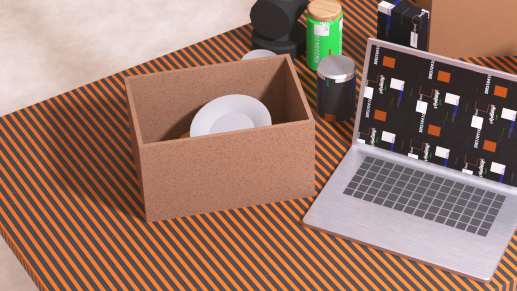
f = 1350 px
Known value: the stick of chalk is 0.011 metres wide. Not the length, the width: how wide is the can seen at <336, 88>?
~0.07 metres
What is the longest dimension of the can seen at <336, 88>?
~0.13 metres
